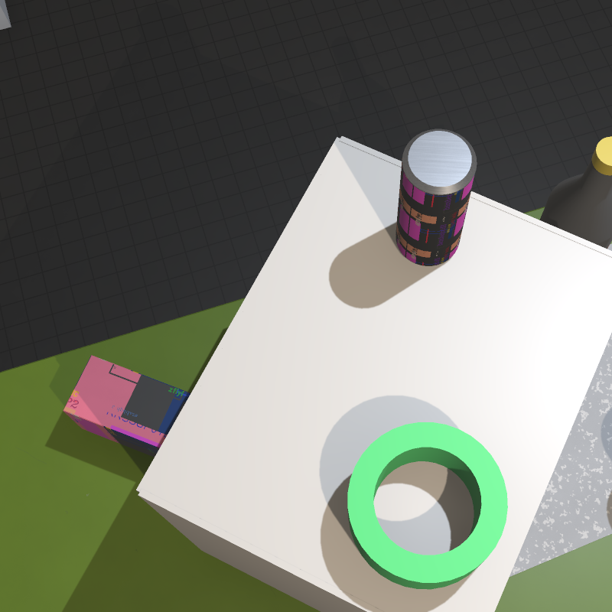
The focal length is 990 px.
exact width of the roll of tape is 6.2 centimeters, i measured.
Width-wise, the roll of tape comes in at 6.2 centimeters.
